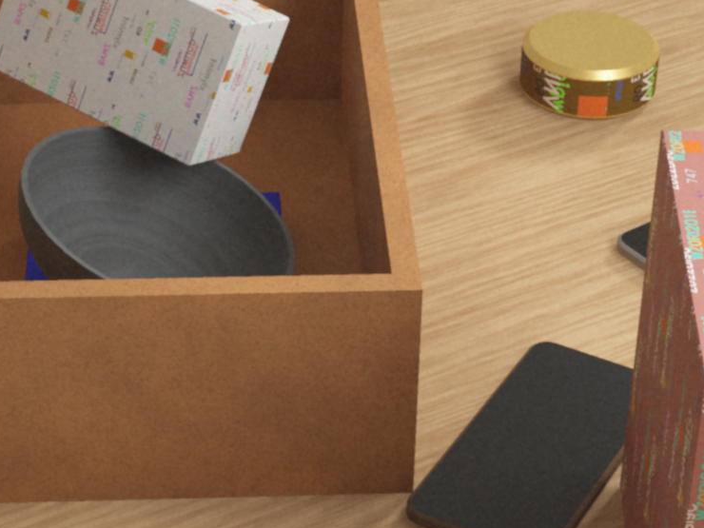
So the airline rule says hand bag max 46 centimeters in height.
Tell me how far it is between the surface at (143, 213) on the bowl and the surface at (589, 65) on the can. 32 centimeters
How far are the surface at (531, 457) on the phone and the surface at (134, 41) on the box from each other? Approximately 29.4 centimeters.
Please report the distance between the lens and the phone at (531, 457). About 105.6 centimeters from the camera.
